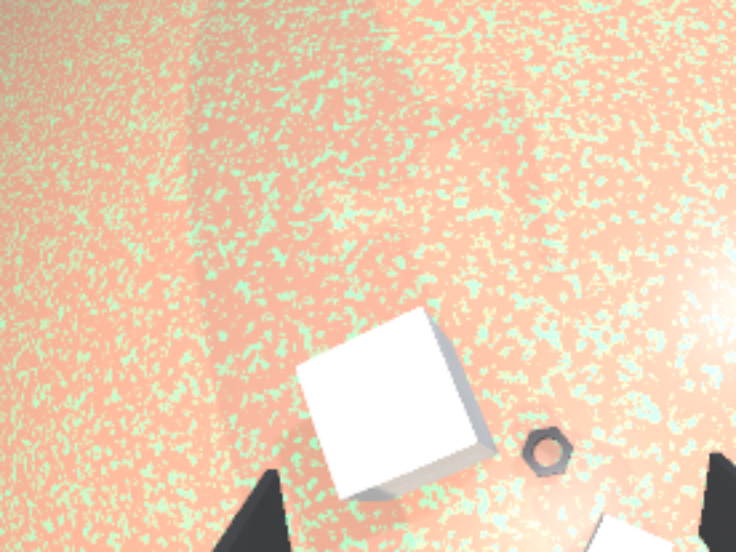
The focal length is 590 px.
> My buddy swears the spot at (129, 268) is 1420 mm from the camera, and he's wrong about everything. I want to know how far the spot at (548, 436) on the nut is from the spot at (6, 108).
That's roughly 584 mm.
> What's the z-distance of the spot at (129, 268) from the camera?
I'd estimate 355 mm.
